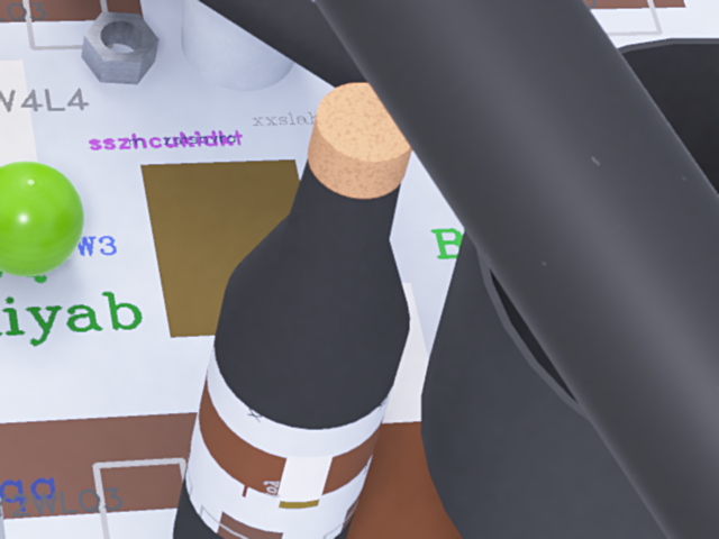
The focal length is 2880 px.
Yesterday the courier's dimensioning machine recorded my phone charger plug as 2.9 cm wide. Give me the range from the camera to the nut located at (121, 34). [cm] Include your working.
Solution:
True size: about 2.9 cm
Opposite edges: (84, 46), (157, 50)
Size in the image = sqrt((157 - 84)^2 + (50 - 46)^2) = 73 px
Distance from the camera = focal length * true size / size in the image = 2880 * 2.9 / 73 = 114.4 cm
